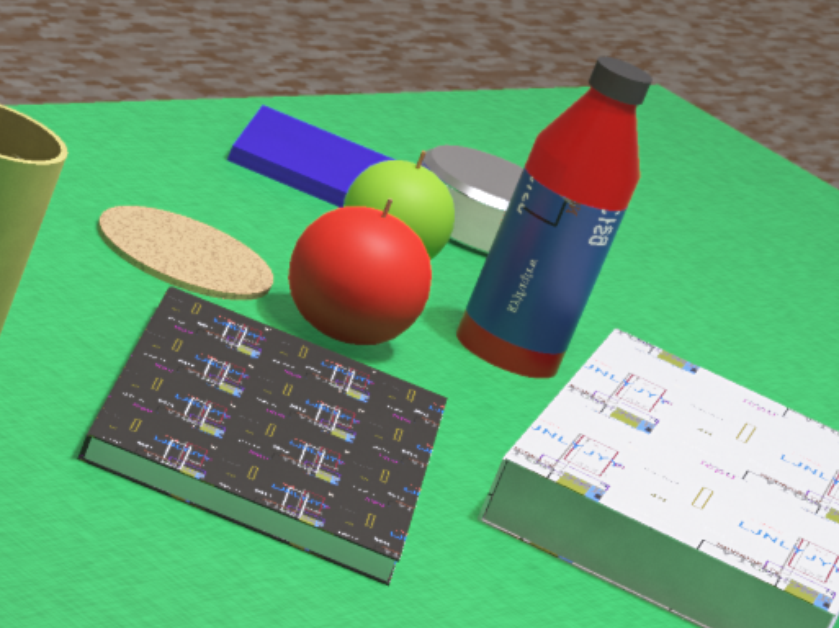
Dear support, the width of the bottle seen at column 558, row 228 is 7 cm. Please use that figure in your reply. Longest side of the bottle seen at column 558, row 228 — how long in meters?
around 0.22 m

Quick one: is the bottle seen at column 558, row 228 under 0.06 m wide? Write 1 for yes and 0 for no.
0

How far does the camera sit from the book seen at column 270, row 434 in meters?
around 2.2 m

